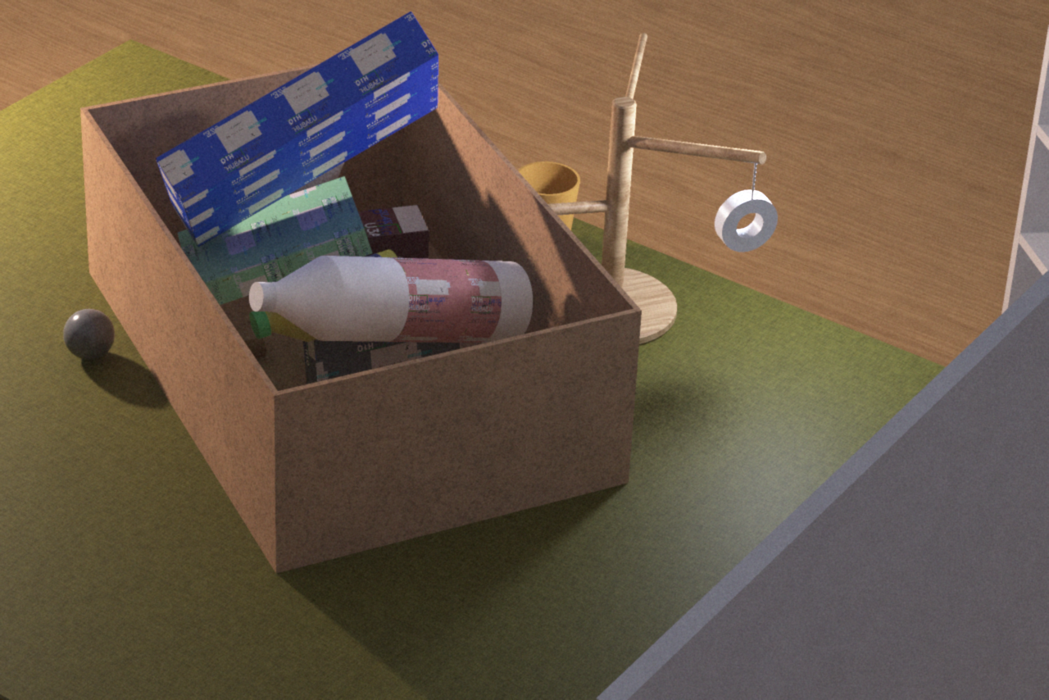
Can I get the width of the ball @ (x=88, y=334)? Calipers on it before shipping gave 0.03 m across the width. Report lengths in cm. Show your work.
Real size = 3.0 cm (your figure)
Answer: 3.0 cm
